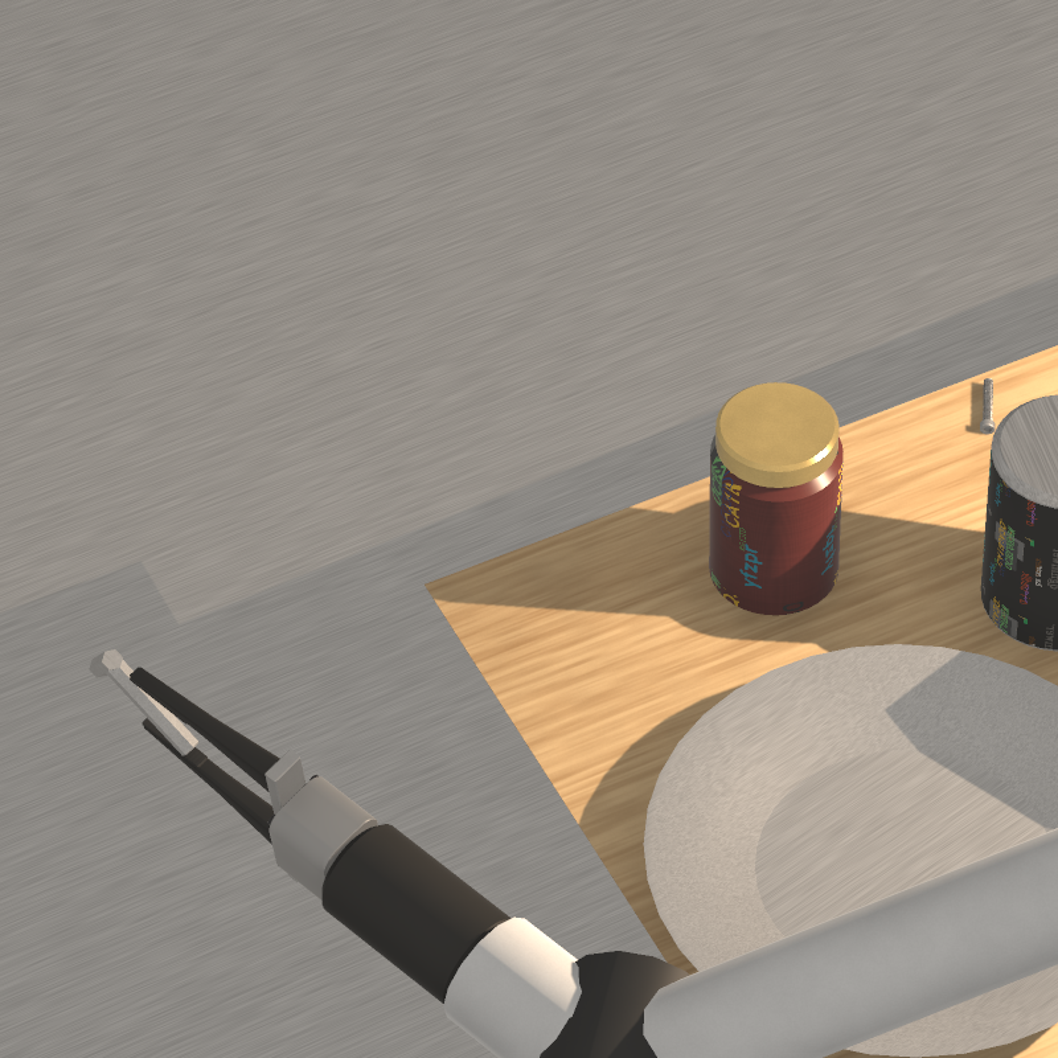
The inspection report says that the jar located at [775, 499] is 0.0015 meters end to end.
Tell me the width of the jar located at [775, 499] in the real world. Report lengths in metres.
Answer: 0.06 meters
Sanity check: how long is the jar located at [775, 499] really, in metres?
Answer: 0.0015 meters can't be right. It looks like about 0.12 meters.
